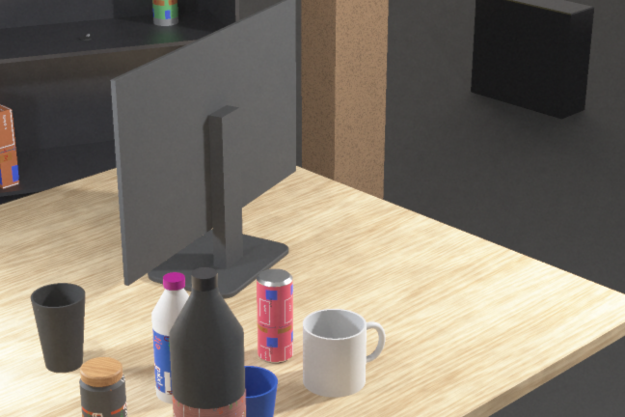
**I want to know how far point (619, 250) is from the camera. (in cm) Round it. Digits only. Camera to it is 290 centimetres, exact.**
290

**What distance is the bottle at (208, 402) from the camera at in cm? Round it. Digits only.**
116

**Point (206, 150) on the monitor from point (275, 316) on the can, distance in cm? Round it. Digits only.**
27

